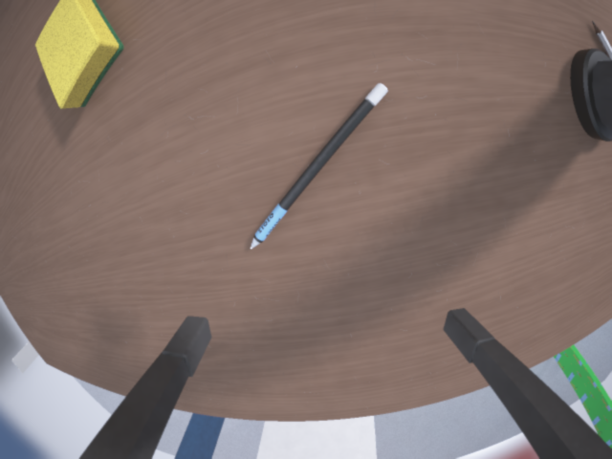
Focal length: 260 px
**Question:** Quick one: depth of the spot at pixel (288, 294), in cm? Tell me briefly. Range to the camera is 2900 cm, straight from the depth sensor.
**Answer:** About 21.1 cm, going by the photo. Is 2900 cm a typo?

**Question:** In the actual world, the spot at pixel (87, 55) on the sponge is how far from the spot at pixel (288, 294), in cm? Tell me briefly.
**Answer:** Around 26.1 cm, point to point.

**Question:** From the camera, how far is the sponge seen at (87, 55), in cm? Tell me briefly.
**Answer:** Close to 11.1 cm.

